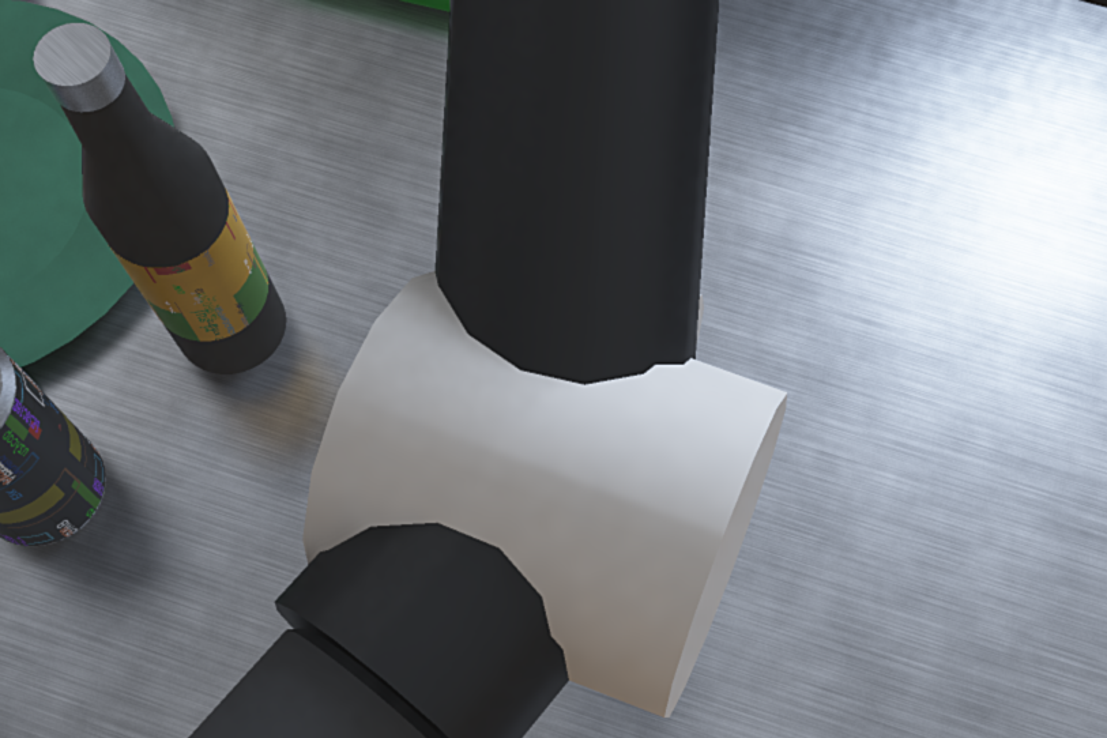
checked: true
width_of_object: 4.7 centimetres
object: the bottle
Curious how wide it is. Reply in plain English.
The bottle has a width of 4.7 centimetres.
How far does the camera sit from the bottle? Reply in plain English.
The scene depth at the bottle is 50.3 centimetres.
